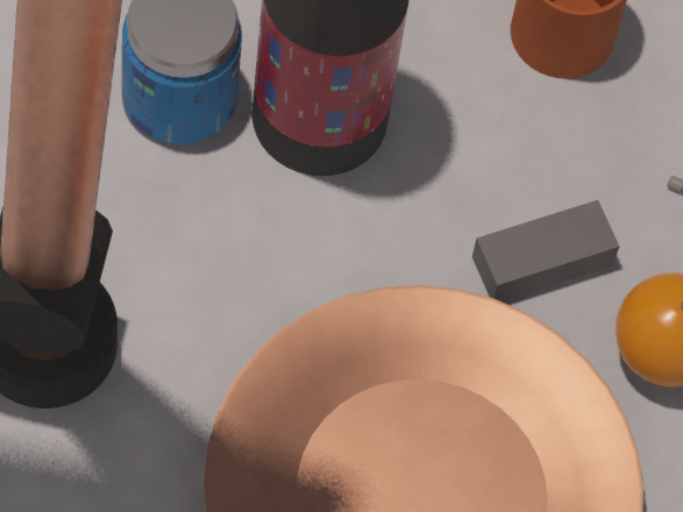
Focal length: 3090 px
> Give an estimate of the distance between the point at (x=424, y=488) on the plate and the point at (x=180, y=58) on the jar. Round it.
About 0.3 m apart.
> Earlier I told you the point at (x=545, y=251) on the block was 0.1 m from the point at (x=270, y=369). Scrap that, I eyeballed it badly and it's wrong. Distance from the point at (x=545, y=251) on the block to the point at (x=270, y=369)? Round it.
Looks like 0.2 m.
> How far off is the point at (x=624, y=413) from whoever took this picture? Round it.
It's 1.9 m away.
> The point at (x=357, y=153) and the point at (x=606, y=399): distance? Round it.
That's roughly 0.2 m.
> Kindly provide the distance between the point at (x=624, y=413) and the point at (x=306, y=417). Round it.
The distance is about 0.2 m.
